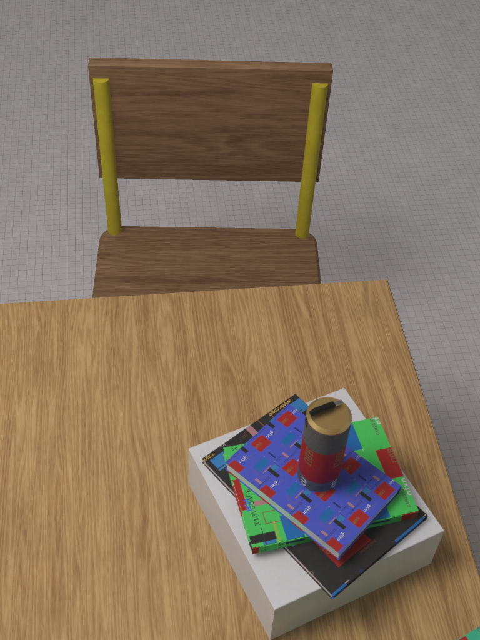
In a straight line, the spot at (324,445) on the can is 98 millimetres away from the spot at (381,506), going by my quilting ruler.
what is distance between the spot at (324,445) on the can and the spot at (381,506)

It comes to 98 millimetres.

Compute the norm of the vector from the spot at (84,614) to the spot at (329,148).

I get 1391 millimetres.

